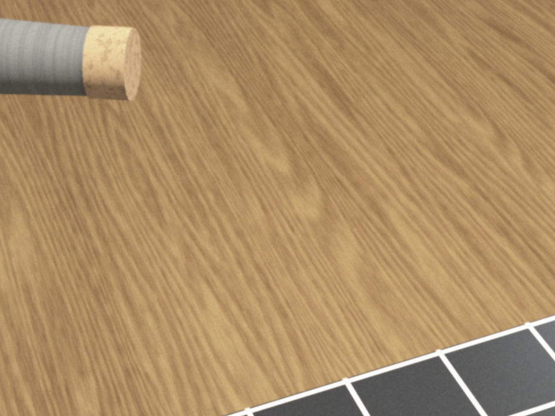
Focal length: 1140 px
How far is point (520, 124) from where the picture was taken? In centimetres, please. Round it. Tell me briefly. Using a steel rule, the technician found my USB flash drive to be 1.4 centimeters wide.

Relative to the camera, point (520, 124) sits at a depth of 243 centimeters.

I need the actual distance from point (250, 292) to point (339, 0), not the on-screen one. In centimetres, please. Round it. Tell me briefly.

A straight line from point (250, 292) to point (339, 0) would be 112 centimeters long.

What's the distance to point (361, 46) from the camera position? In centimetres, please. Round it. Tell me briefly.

Seen from the camera, point (361, 46) lies at a depth of 271 centimeters.

